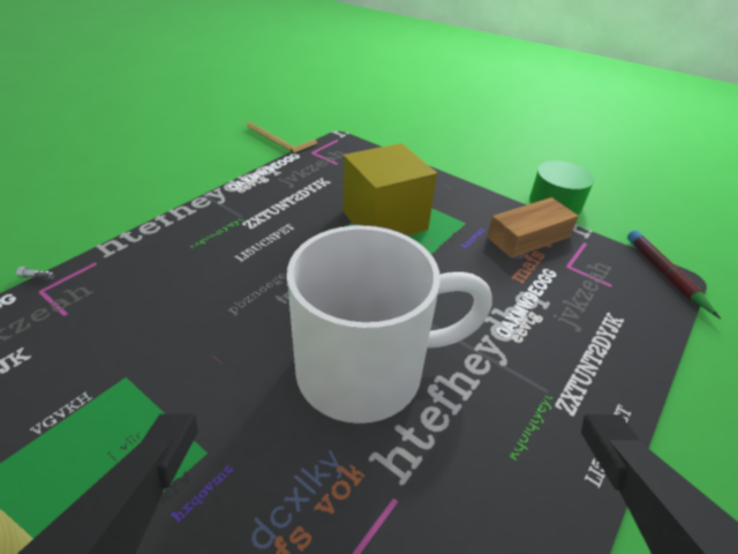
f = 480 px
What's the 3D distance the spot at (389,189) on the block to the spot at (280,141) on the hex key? 7.5 in
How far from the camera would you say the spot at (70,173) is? 17.4 in
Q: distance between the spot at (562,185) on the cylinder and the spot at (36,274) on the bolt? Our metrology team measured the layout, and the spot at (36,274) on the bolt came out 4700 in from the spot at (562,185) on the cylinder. That 4700 in doesn't fit this picture. I'd estimate 16 in.
